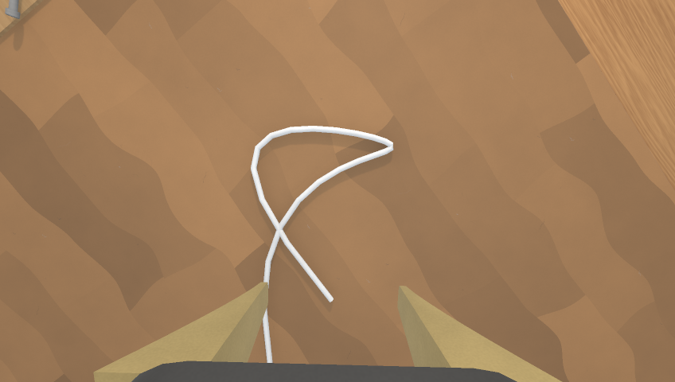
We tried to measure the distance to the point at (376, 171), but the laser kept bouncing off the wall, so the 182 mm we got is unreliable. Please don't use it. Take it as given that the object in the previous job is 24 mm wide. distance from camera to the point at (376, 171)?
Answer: Roughly 191 mm
